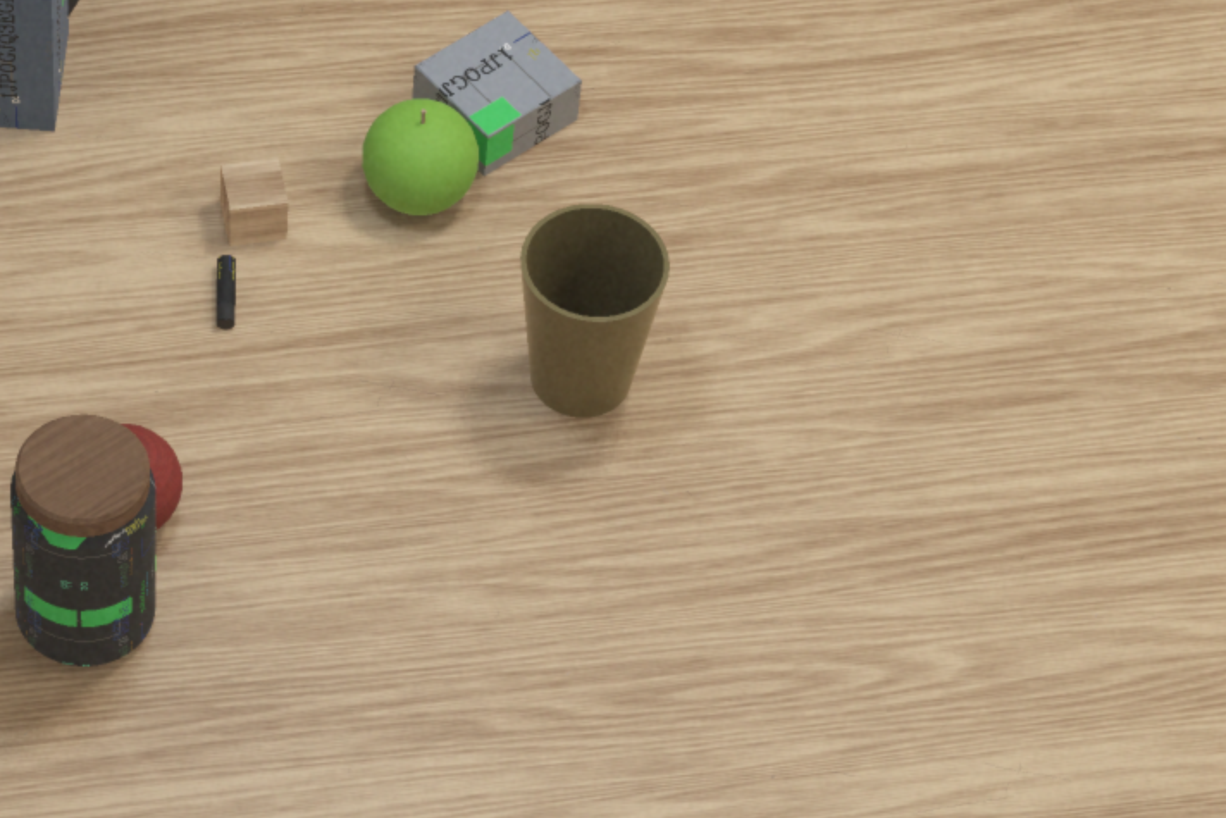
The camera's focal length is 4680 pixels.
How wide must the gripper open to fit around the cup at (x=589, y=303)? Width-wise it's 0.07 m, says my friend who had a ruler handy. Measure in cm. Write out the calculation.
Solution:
True span ≈ 7.0 cm (your figure)
No estimate is needed, so the answer is 7.0 cm.
